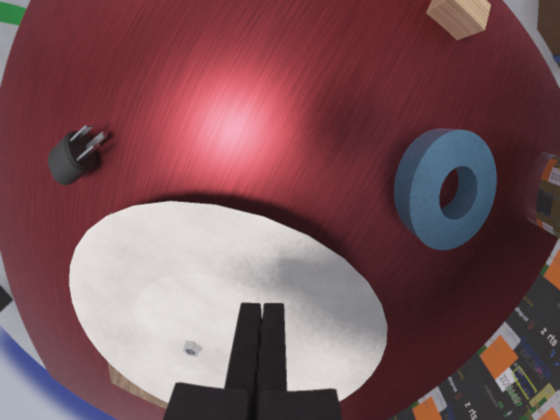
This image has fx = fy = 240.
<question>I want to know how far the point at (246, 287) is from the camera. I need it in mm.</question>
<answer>142 millimetres</answer>
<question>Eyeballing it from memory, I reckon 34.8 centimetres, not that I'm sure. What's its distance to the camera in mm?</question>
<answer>142 millimetres</answer>
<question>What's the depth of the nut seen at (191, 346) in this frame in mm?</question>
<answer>158 millimetres</answer>
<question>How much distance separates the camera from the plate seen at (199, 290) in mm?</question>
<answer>144 millimetres</answer>
